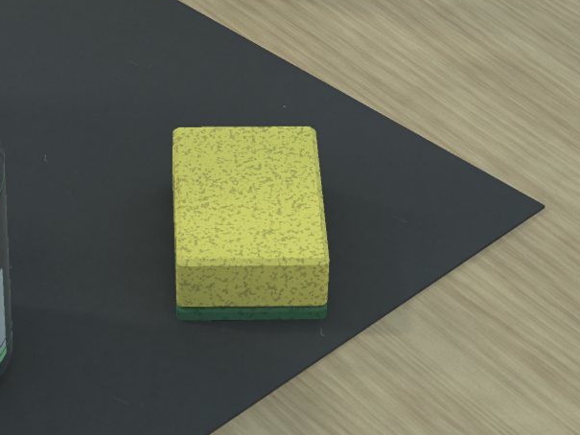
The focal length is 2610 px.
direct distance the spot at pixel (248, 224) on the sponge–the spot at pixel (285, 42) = 17.8 centimetres
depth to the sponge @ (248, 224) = 101.3 centimetres
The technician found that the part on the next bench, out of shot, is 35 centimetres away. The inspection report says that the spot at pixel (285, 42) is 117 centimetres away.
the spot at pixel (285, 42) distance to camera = 117 centimetres
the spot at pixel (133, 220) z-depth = 106.1 centimetres
